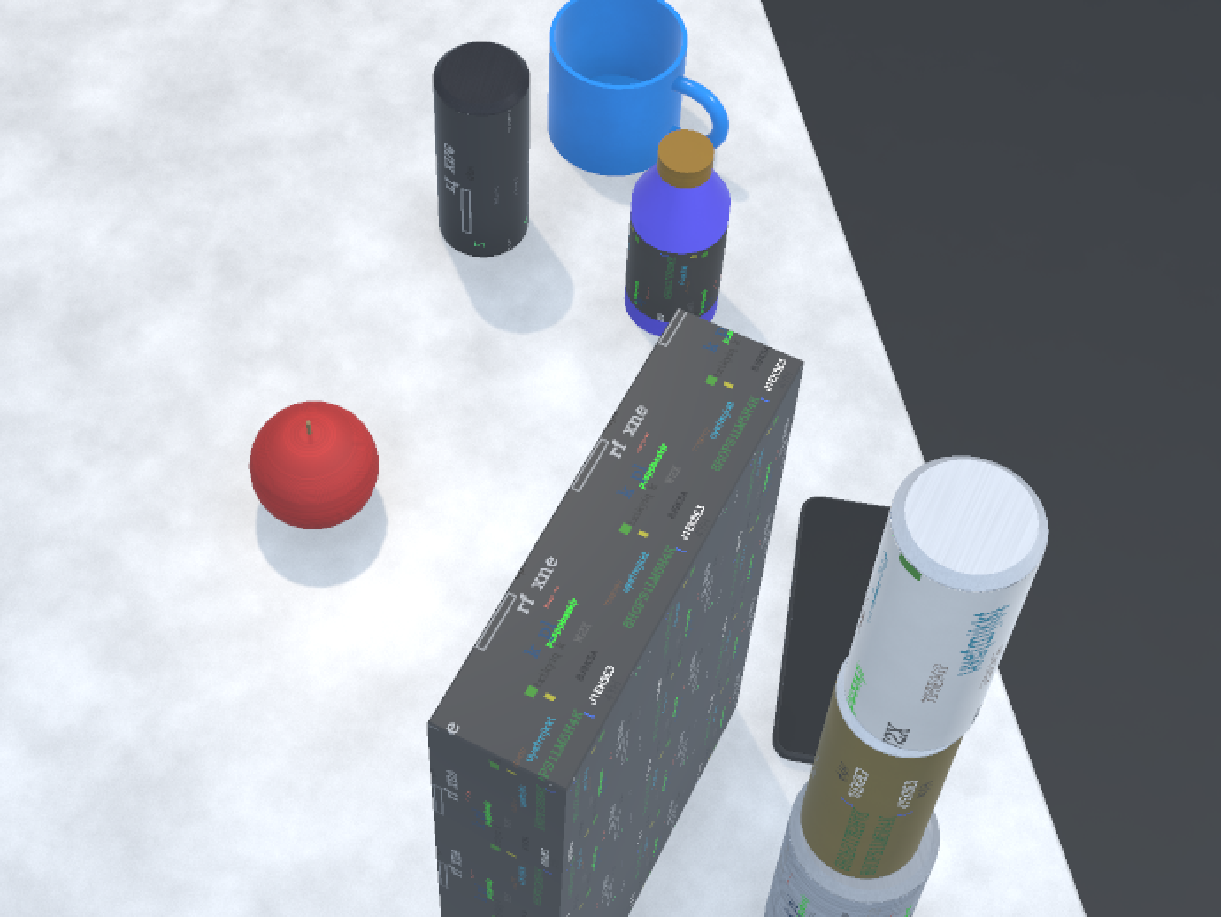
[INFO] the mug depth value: 134 cm.
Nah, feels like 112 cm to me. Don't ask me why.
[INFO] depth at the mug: 134 cm.
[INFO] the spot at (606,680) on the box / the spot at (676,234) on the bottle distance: 44 cm.
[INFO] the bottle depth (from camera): 118 cm.
